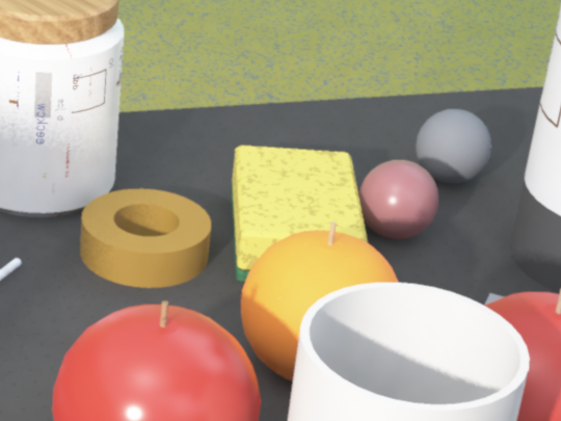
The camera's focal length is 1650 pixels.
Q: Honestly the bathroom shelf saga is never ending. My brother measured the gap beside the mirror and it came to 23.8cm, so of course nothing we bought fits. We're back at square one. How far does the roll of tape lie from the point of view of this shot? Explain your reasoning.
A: Real size ≈ 6.1 cm
Edges: (81, 235), (209, 241)
Size in pixels = sqrt((209 - 81)^2 + (241 - 235)^2) = 128 px
Depth = focal length * real size / size in pixels = 1650 * 6.1 / 128 = 78.6 cm
